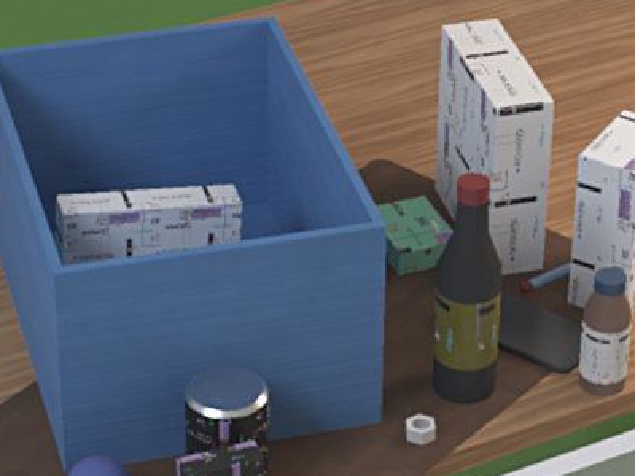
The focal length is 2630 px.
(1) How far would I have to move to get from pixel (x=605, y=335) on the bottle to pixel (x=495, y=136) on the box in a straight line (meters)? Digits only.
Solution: 0.24
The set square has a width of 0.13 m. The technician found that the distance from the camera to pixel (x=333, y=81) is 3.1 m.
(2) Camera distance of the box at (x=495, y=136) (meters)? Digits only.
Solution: 2.67
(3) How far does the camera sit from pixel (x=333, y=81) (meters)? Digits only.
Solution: 3.1
